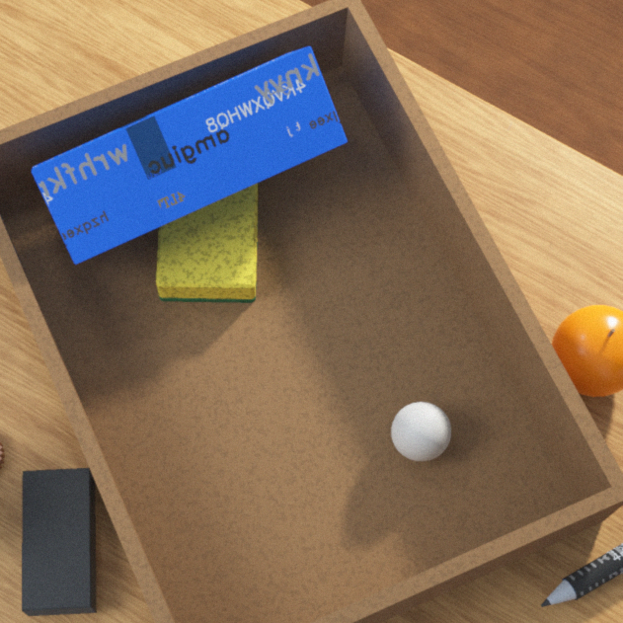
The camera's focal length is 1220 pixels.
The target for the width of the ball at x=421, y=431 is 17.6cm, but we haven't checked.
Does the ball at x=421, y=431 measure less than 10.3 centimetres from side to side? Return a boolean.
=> True
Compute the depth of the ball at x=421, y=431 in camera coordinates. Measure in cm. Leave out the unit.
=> 80.1
